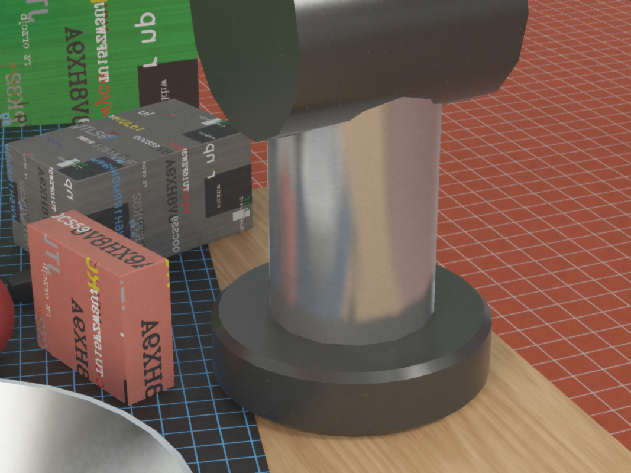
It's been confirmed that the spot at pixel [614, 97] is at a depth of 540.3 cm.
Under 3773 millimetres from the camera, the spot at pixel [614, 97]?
no

